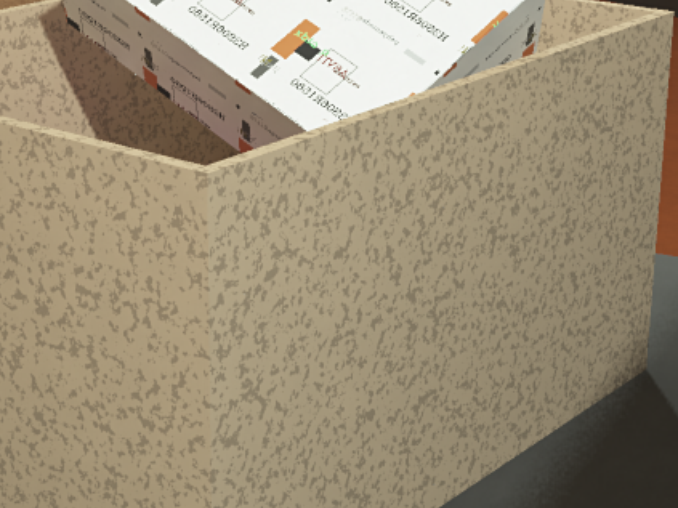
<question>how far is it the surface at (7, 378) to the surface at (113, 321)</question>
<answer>3.3 inches.</answer>
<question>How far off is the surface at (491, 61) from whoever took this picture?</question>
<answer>34.8 inches.</answer>
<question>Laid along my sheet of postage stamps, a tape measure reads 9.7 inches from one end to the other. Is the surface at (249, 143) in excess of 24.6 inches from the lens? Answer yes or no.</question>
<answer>Yes.</answer>
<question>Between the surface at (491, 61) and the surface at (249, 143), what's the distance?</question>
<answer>5.3 inches.</answer>
